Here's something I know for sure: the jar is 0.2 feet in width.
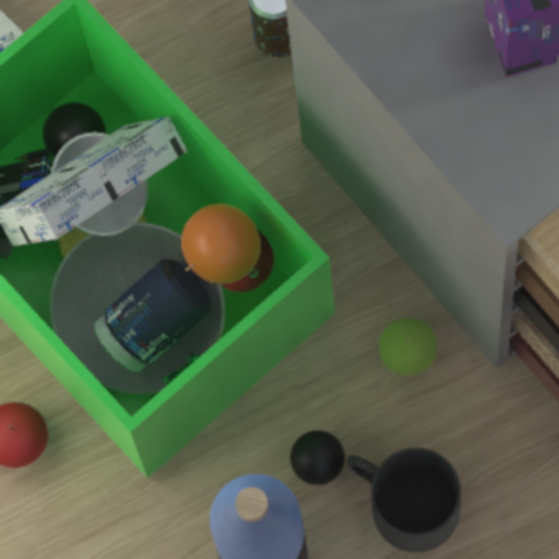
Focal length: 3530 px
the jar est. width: 0.2 feet.
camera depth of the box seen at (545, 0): 8.7 feet.
